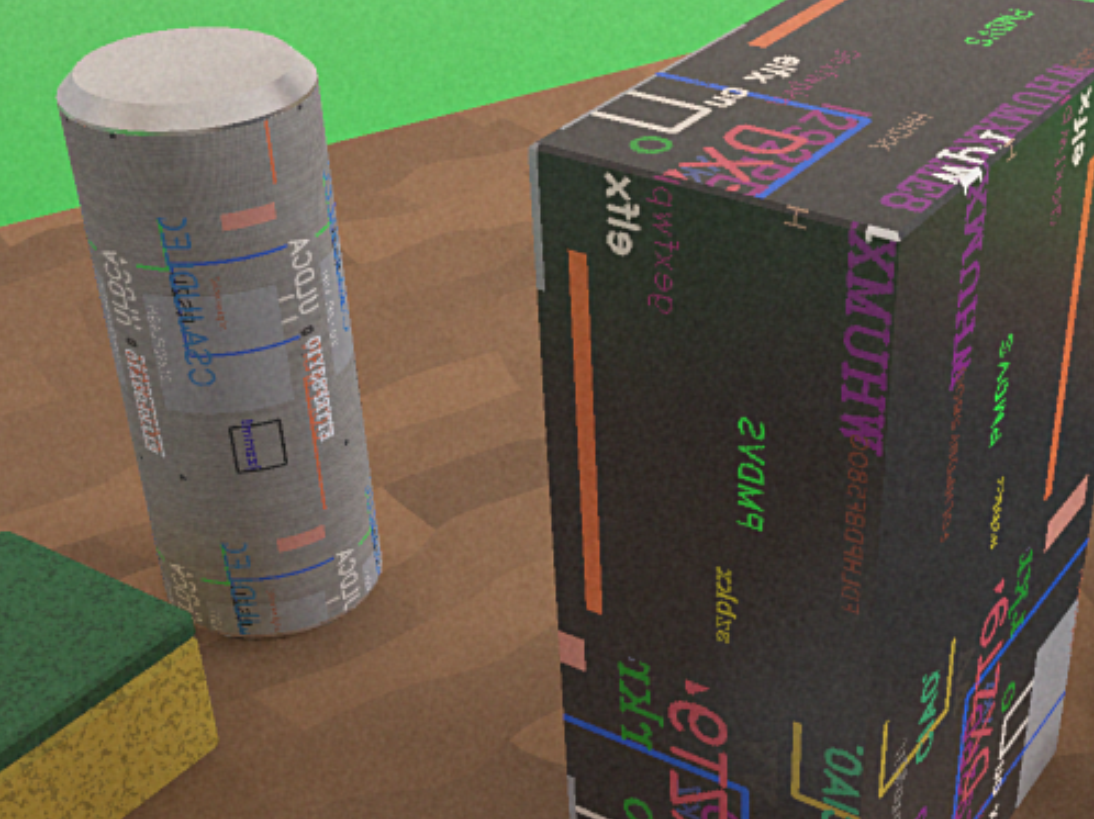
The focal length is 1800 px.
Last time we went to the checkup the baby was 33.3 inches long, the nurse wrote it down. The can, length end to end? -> I'd put the can at 5.4 inches.
